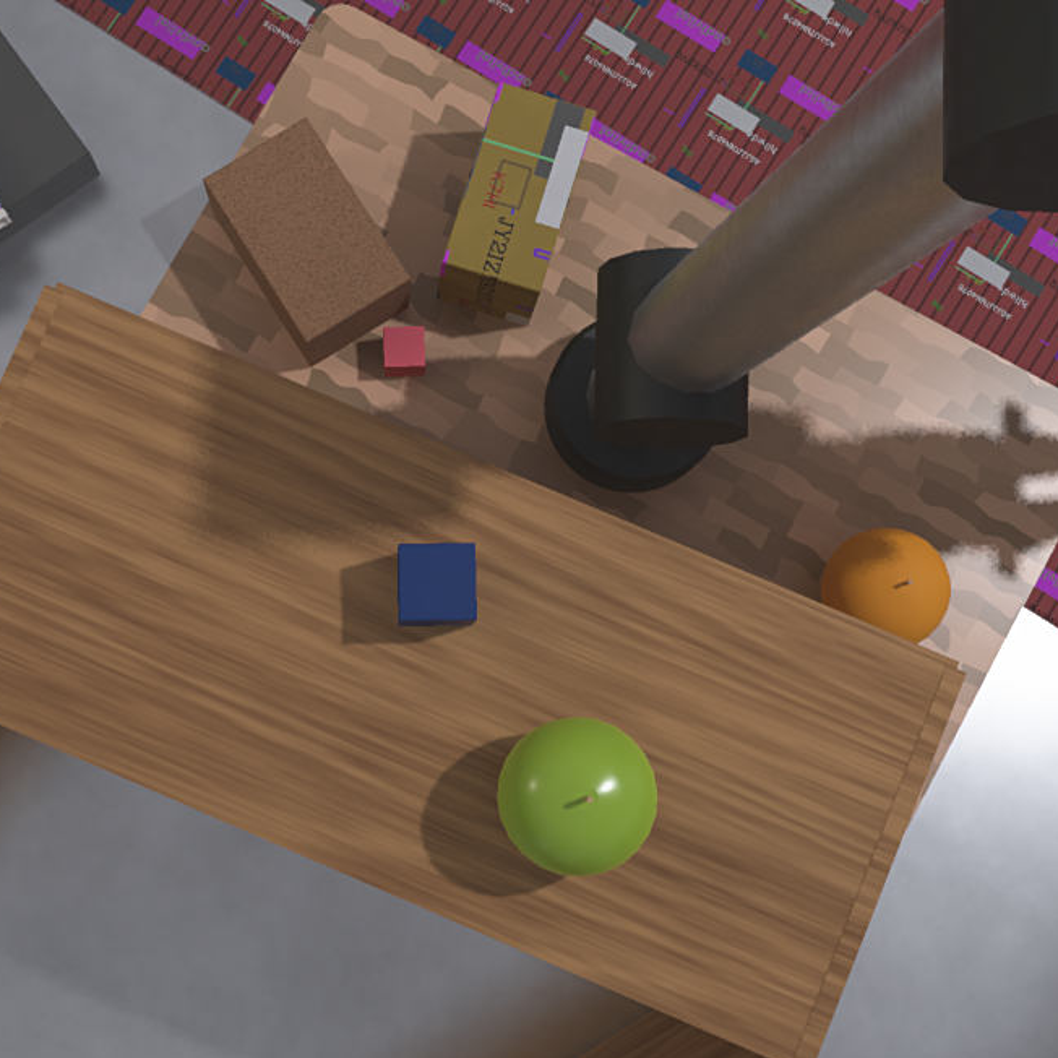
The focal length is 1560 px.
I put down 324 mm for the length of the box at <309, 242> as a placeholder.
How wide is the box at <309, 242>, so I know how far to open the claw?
79 mm
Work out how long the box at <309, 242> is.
127 mm
